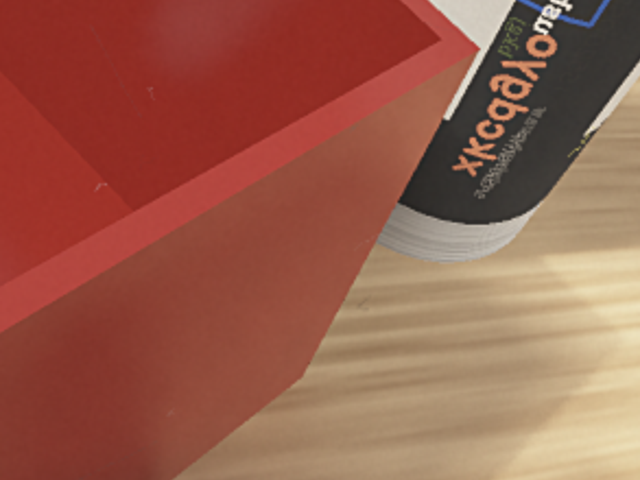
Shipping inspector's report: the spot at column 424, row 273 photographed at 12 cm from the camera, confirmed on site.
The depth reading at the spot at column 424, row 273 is 12 cm.
